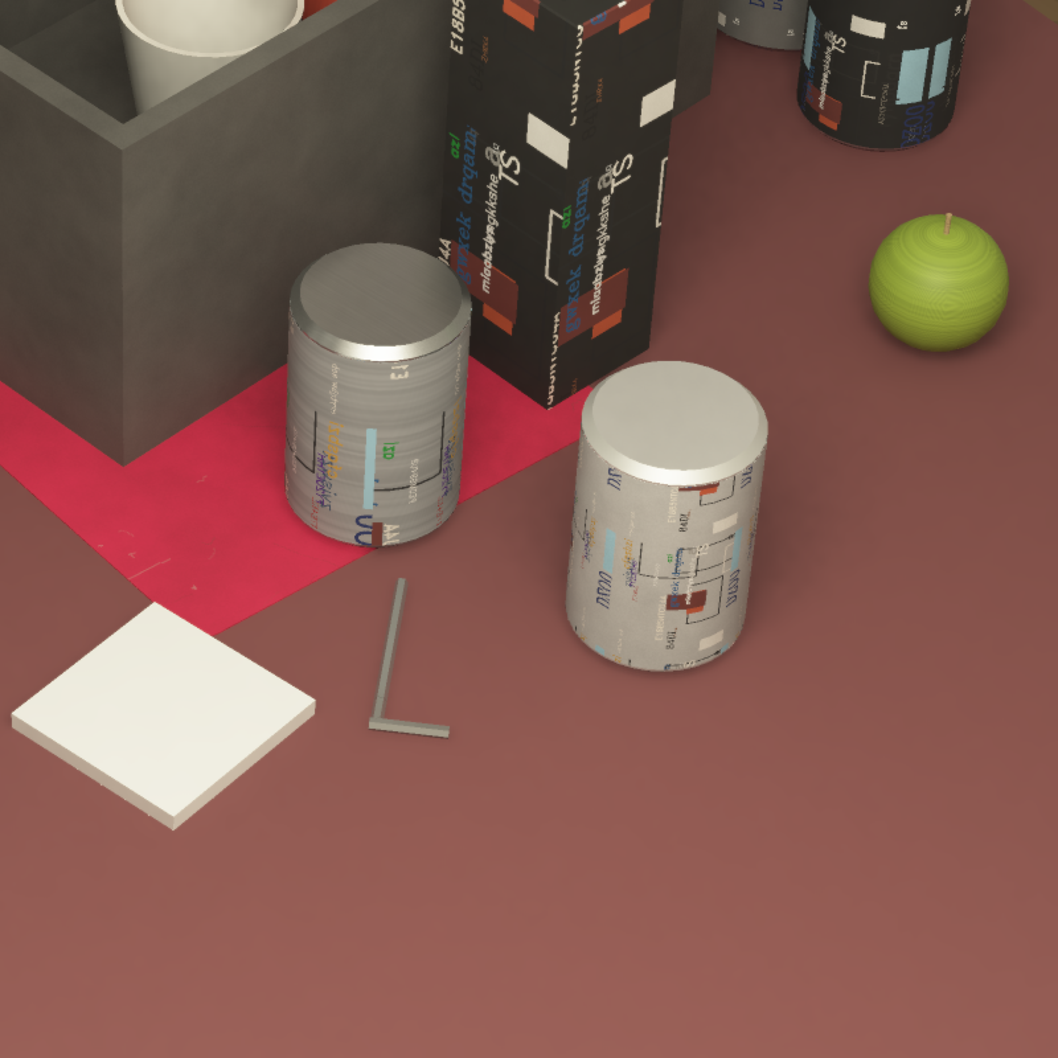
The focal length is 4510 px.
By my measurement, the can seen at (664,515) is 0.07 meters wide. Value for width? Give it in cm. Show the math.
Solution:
Actual span = 7.0 cm (from the question)
There's nothing to calculate: the width is 7.0 cm.
